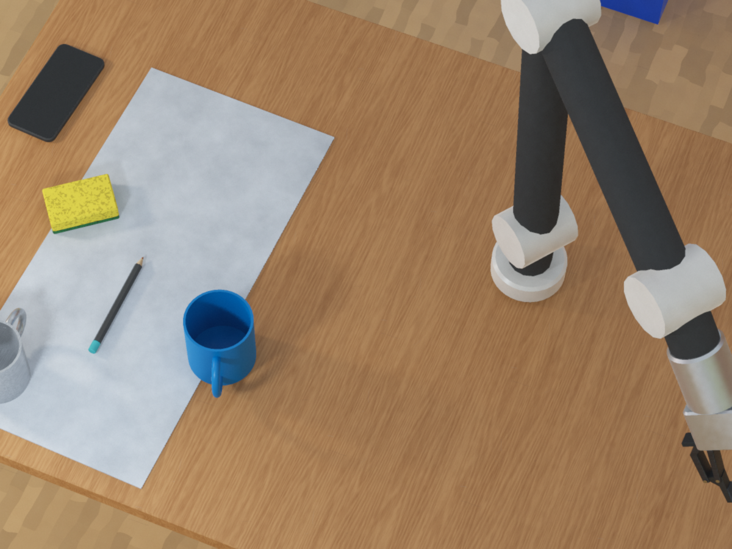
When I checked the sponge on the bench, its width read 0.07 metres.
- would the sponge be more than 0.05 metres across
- Yep.
